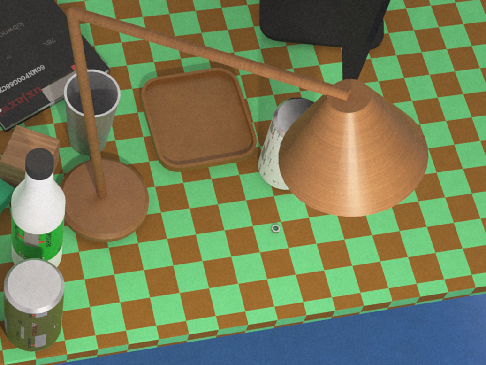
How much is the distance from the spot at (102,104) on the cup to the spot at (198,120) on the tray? 0.4 ft
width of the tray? 0.4 ft
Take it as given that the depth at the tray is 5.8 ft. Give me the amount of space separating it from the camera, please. 5.8 ft
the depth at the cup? 5.6 ft
